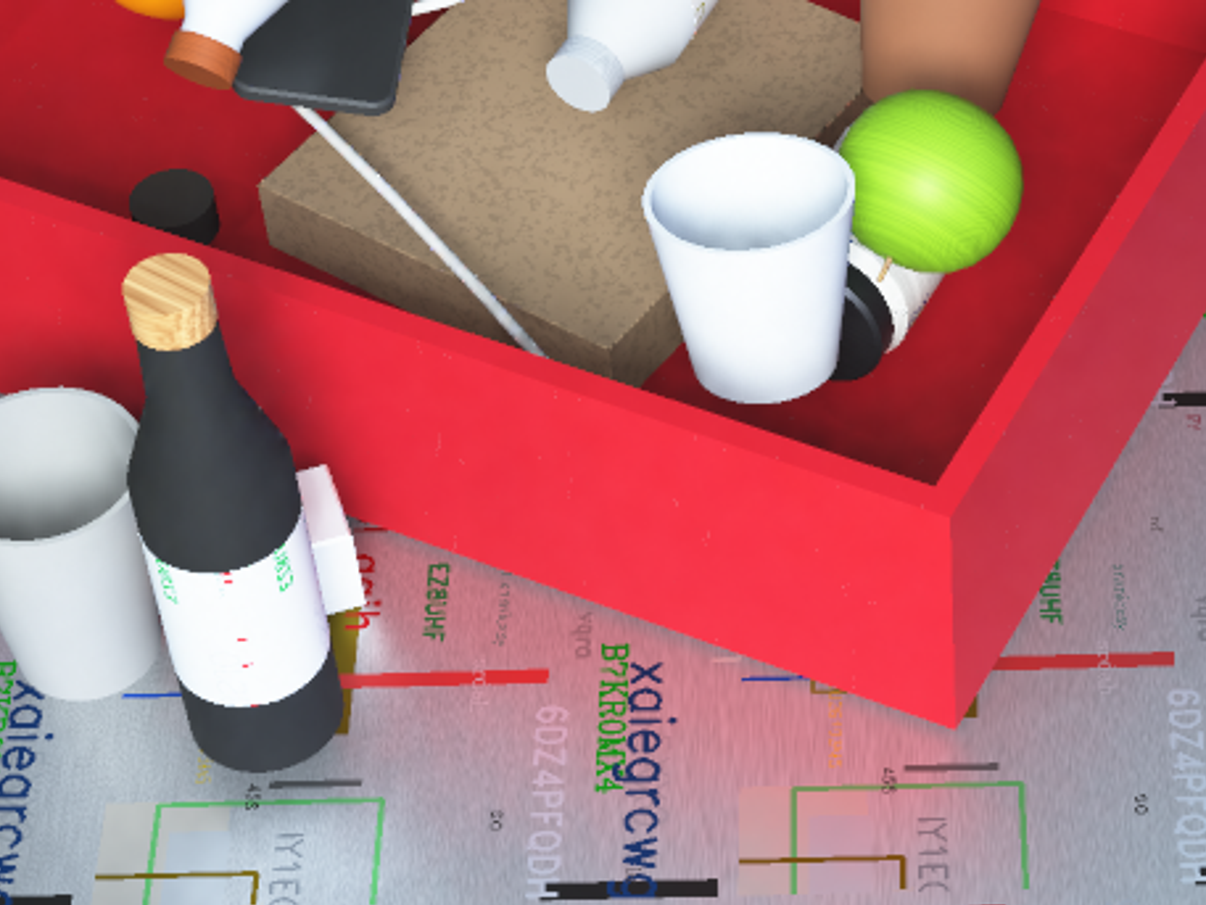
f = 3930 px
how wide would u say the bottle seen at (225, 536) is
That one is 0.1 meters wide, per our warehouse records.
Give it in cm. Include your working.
Actual size = 10.0 cm (as stated)
So the width is 10.0 cm.
